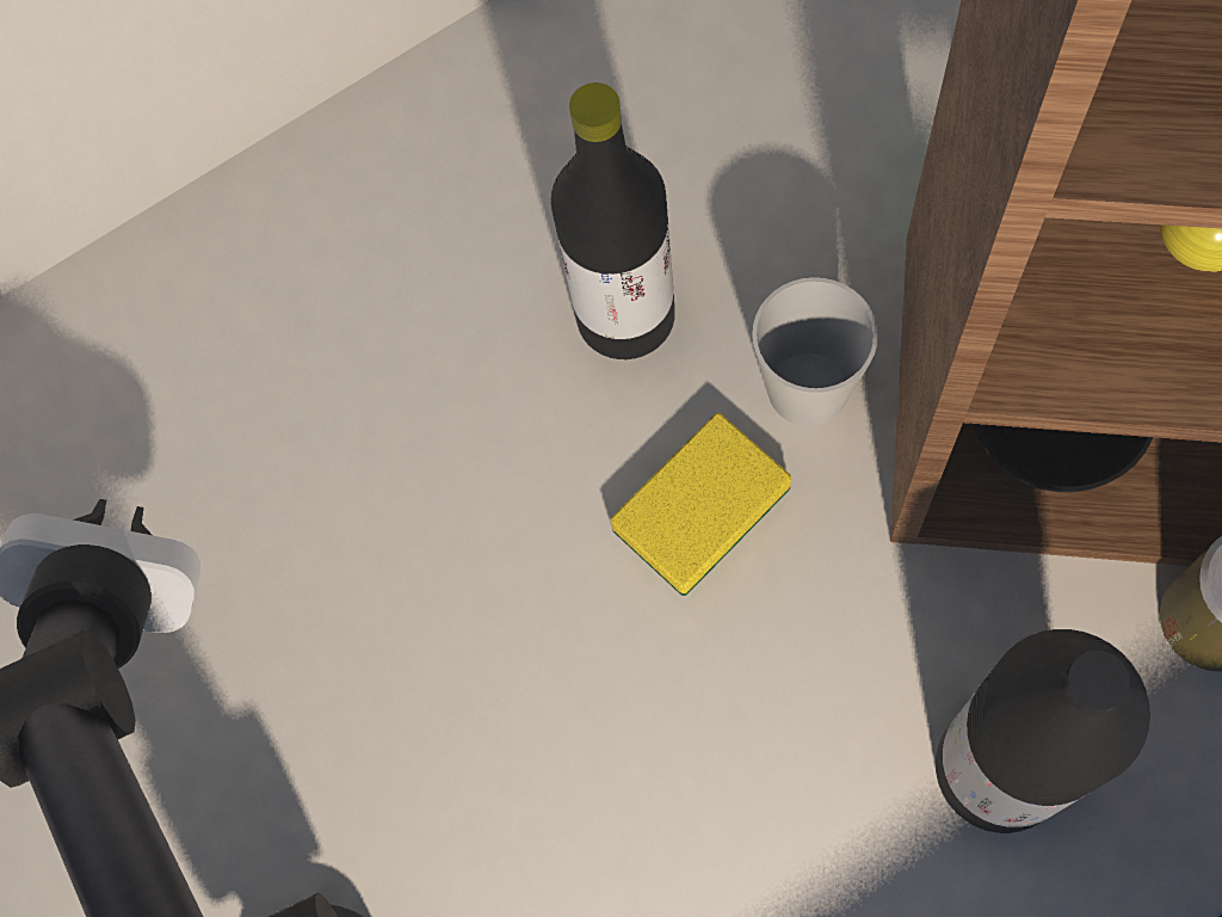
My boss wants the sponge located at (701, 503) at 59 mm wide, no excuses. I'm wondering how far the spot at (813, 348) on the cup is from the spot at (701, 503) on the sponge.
151 mm
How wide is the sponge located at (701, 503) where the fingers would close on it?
Something like 78 mm.
